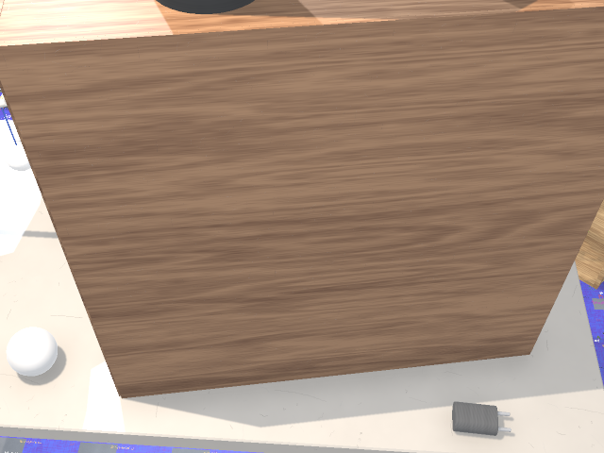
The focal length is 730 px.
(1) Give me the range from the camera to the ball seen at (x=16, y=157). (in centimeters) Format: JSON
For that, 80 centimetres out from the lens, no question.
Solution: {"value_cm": 80}
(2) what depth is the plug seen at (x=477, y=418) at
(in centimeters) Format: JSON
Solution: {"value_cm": 80.2}
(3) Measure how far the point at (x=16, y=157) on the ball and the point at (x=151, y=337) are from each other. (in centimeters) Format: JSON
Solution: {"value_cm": 25.2}
